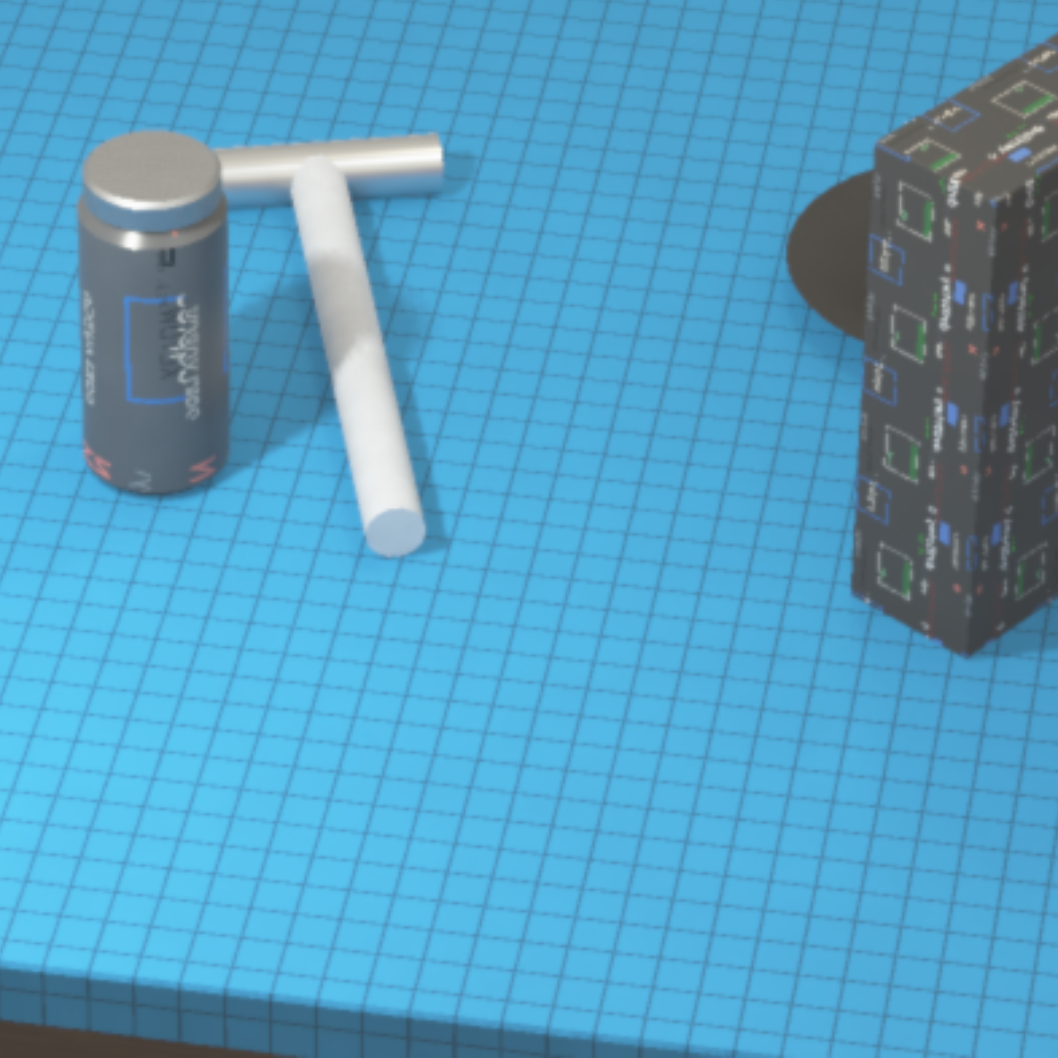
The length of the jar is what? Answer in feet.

0.5 ft.

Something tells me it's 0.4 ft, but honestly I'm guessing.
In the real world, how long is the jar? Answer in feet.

0.5 ft.

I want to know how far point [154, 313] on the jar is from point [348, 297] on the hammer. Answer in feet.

0.5 ft.

